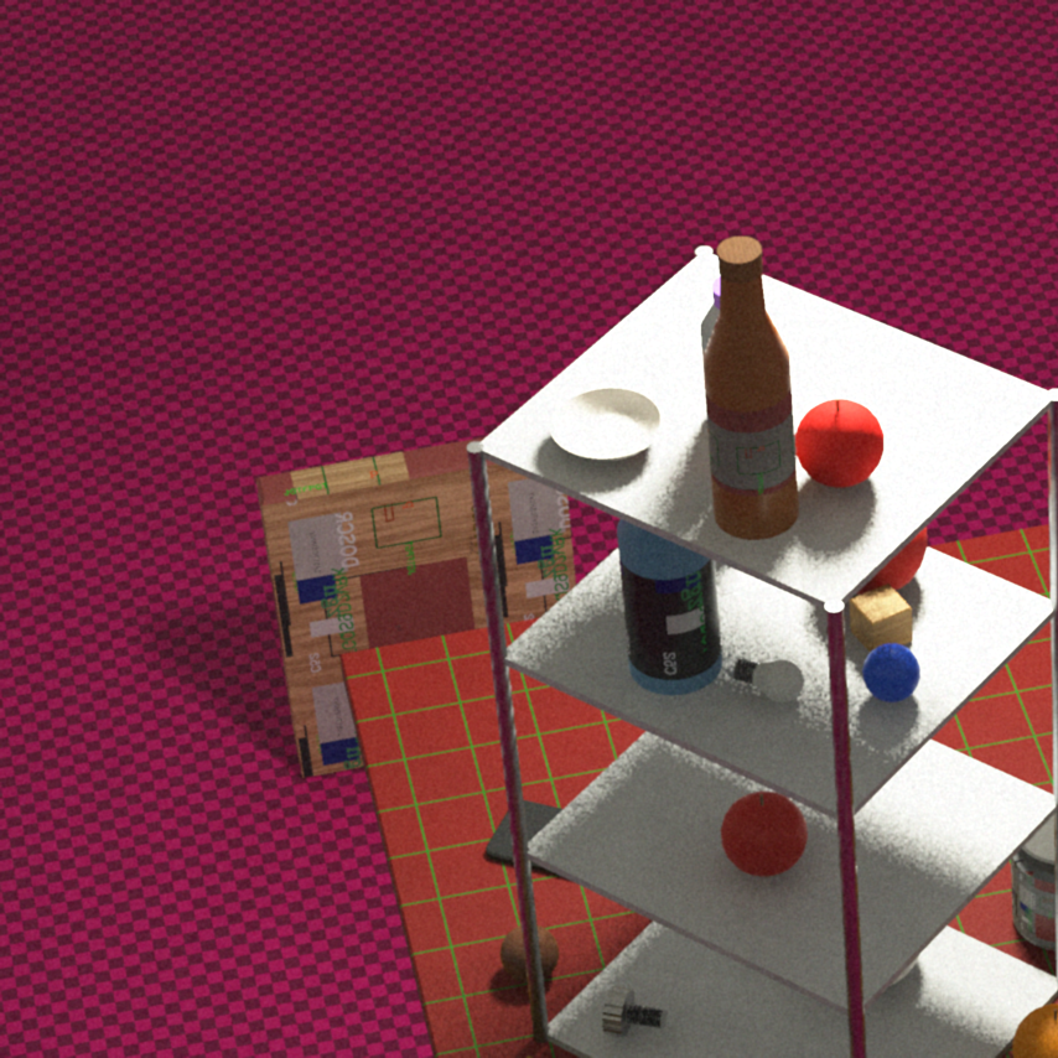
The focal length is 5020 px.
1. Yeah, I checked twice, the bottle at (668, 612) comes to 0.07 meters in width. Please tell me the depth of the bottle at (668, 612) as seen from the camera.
3.67 meters.
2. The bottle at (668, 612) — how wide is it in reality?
0.07 meters.
